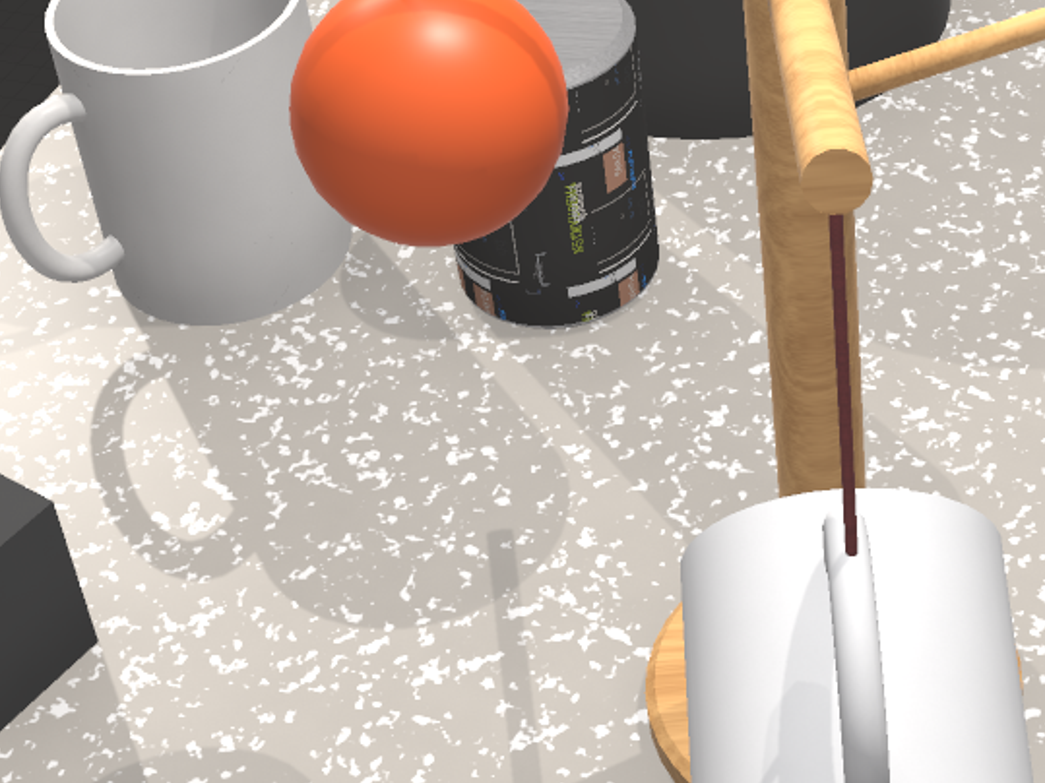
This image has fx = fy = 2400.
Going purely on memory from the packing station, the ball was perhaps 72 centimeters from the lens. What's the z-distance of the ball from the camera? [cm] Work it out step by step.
Physical size ≈ 6.5 cm
Opposite edges: (331, 10), (527, 206)
Size in pixels = √((527 - 331)² + (206 - 10)²) = 277 px
Depth = focal length · physical size / size in pixels = 2400 · 6.5 / 277 = 56.3 cm
